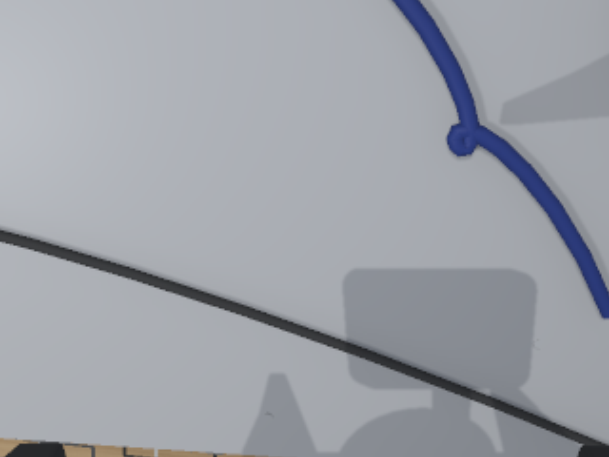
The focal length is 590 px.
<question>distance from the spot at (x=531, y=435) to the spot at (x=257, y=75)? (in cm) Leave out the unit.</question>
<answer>18.6</answer>
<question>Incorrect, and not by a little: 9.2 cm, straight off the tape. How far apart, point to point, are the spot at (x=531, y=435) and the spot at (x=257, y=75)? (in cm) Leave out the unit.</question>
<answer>9.2</answer>
